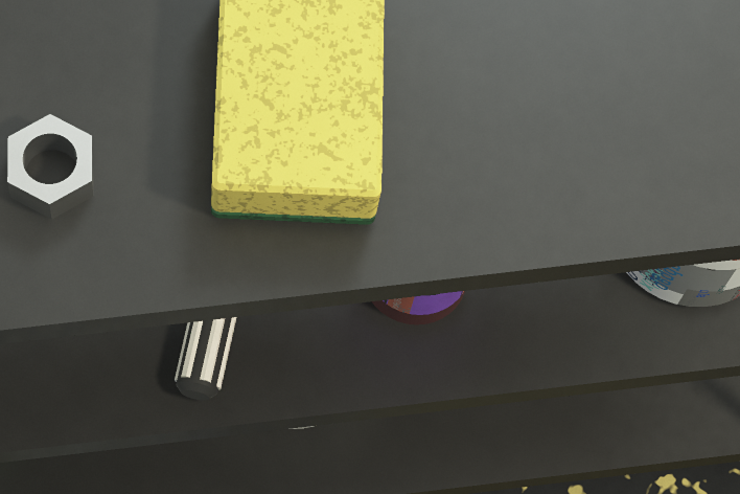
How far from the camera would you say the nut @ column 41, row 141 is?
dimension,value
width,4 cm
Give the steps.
Physical size ≈ 4.0 cm (from the question)
Edges: (7, 166), (92, 166)
Size in pixels = 92 - 7 = 85 px
Focal length ≈ 2320 px
Depth = focal length · physical size / size in pixels = 2320 · 4.0 / 85 = 109.2 cm
